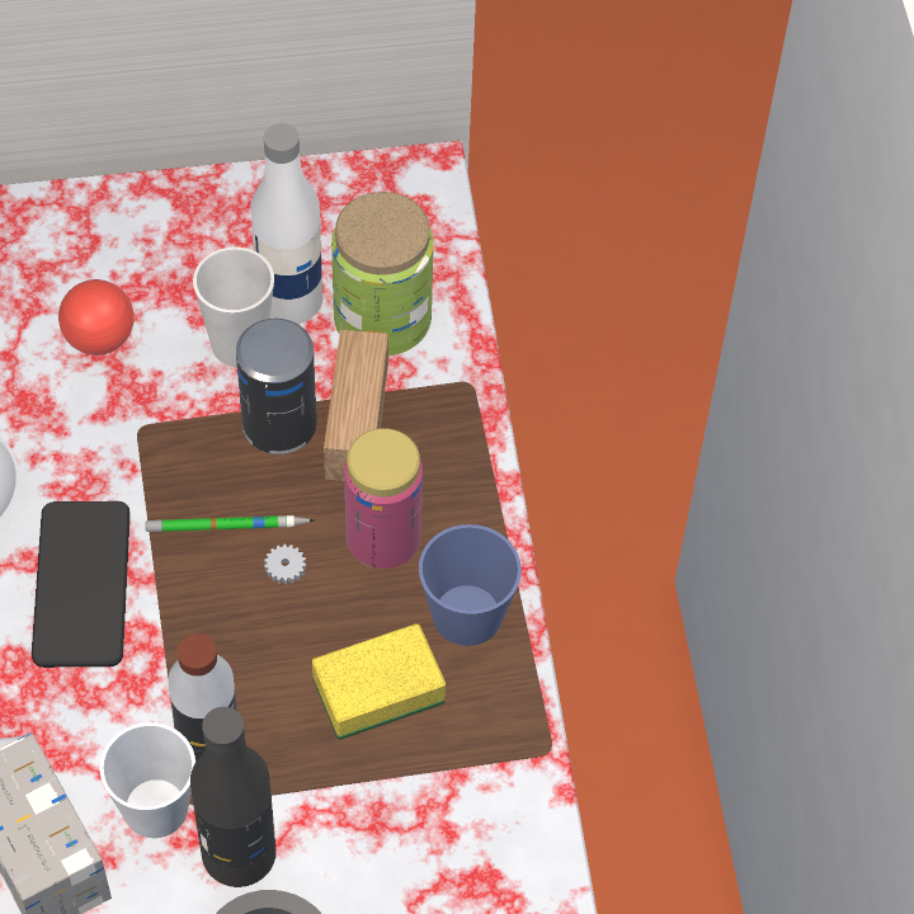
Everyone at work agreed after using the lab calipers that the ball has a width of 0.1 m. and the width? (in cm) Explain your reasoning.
Actual size = 10.0 cm (given)
No estimate is needed, so the answer is 10.0 cm.
